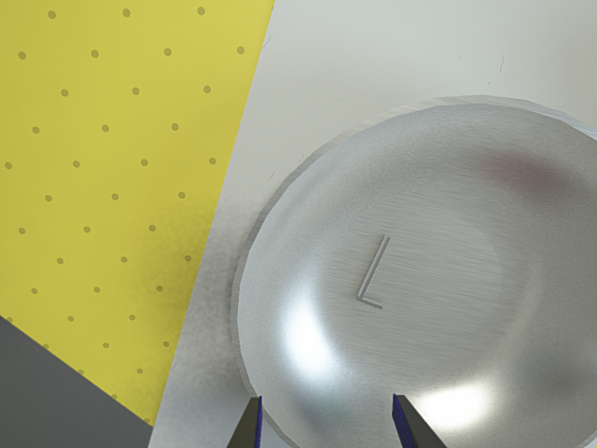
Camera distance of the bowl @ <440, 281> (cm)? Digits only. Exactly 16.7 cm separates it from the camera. 16.7
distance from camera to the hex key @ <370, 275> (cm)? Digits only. 16.4
